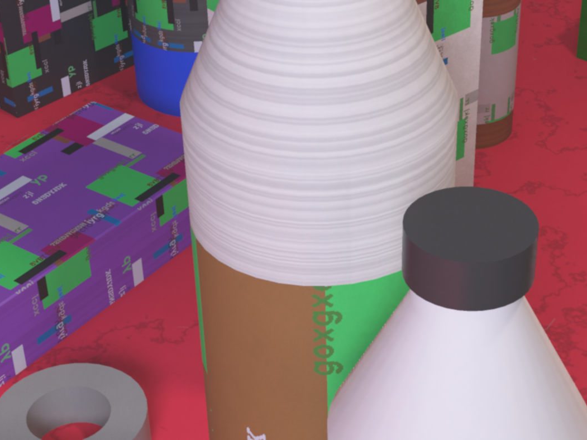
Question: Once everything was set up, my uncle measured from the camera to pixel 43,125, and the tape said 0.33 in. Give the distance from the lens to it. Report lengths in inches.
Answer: 0.33 in can't be right. It looks like about 28.9 in.

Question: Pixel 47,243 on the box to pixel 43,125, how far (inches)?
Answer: 6.9 in or so.

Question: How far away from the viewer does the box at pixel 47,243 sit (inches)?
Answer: It's 22.6 in away.

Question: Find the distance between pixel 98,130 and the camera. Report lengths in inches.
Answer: 25.6 in or so.

